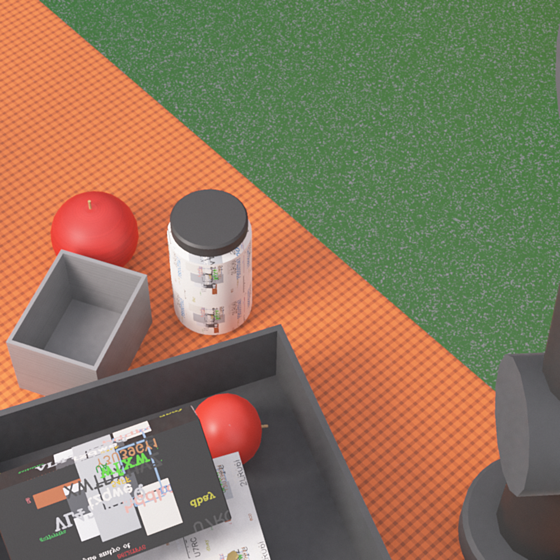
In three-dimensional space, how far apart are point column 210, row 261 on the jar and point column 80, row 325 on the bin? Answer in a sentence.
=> Measured point to point, point column 210, row 261 on the jar and point column 80, row 325 on the bin are 170 mm apart.
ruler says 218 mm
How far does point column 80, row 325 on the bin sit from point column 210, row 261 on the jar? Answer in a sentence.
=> The vector from point column 210, row 261 on the jar to point column 80, row 325 on the bin has a length of 218 mm.
